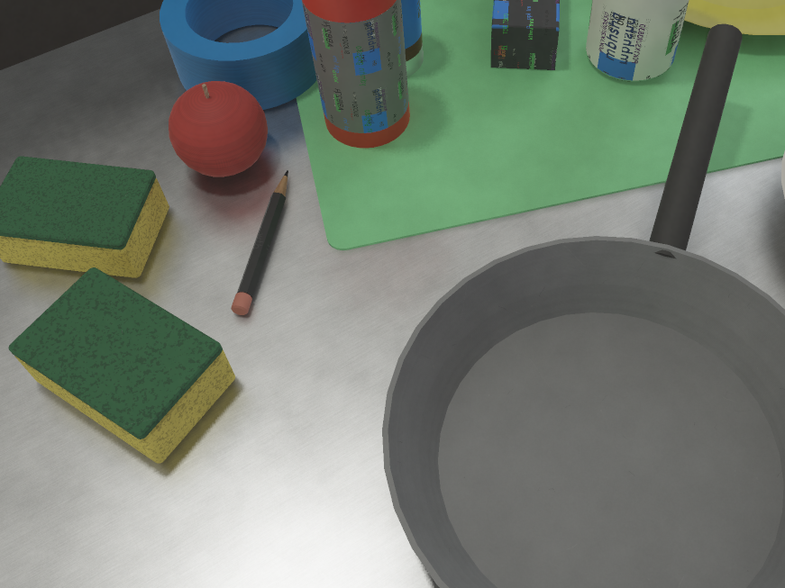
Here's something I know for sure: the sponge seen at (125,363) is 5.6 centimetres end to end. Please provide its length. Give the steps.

Actual span = 5.6 cm, as given
Answer: 5.6 cm
